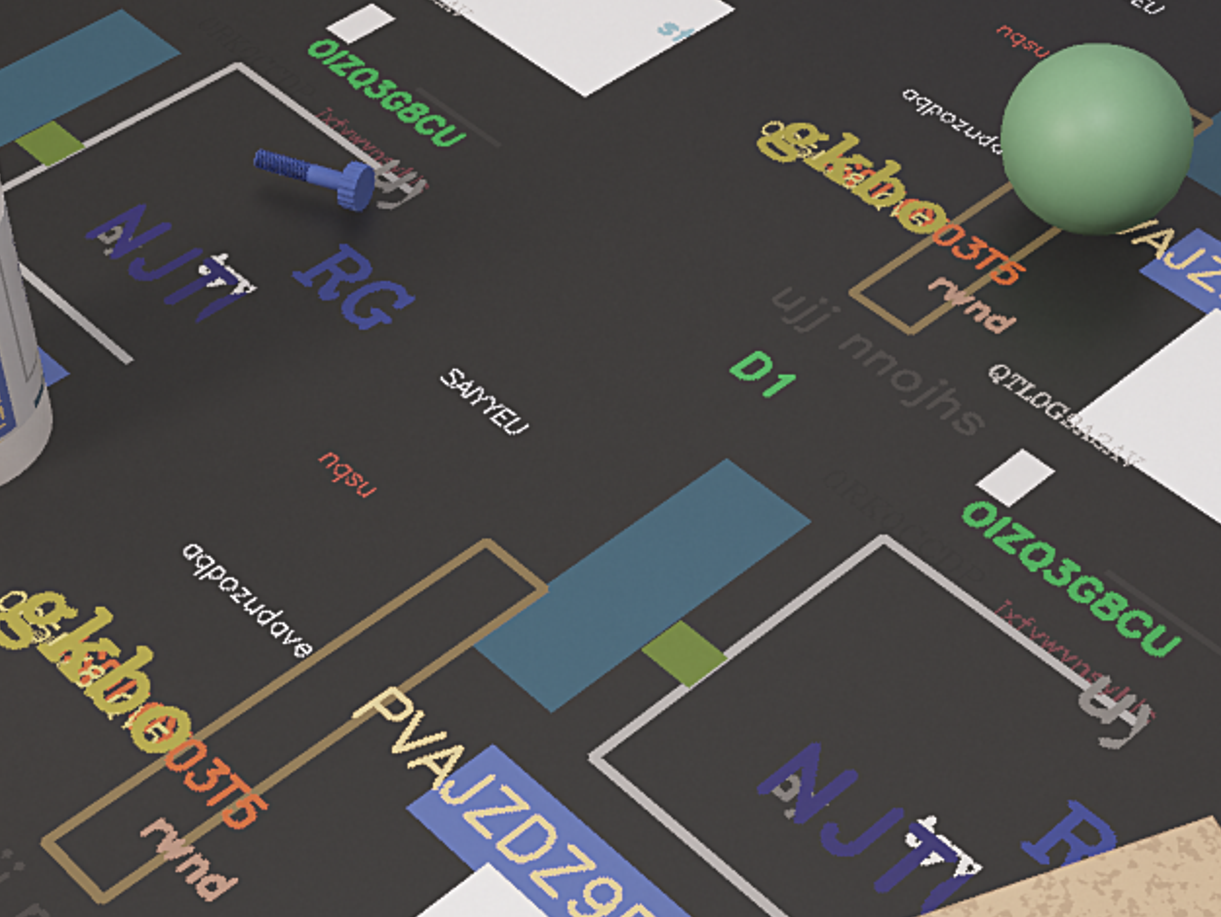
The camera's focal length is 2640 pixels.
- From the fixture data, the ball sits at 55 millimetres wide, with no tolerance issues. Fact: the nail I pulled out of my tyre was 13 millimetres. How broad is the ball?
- 55 millimetres
